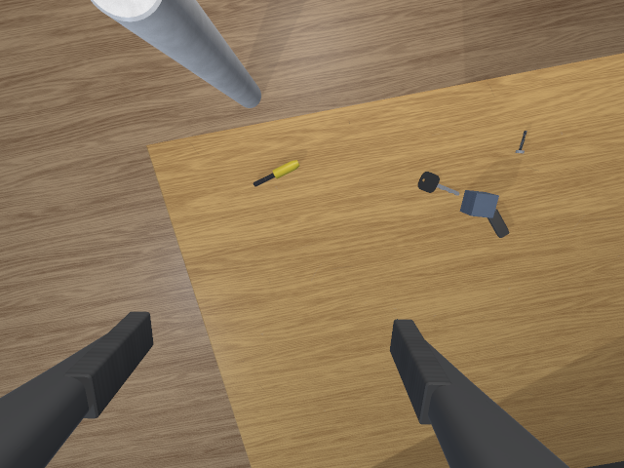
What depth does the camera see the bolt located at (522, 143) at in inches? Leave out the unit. 15.5
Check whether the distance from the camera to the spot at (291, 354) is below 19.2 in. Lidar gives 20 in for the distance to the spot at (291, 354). no
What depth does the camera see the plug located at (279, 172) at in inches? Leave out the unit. 16.2
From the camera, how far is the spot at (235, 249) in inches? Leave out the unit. 17.8
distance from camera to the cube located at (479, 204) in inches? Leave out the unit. 16.3
